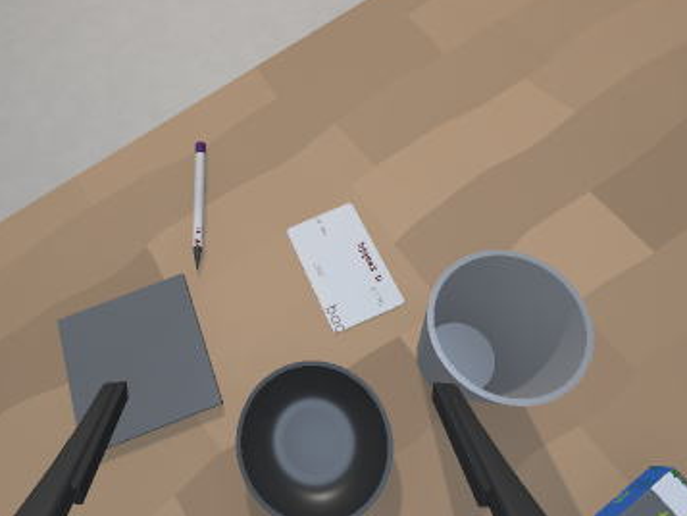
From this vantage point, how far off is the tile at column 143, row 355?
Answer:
Approx. 0.331 m
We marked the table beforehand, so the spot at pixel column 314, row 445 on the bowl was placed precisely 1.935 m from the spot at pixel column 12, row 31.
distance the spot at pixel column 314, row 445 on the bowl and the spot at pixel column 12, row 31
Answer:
1.935 m
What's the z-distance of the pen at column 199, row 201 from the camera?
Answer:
Approx. 0.37 m
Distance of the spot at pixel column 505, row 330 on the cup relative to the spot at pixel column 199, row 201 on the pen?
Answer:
Approx. 0.23 m
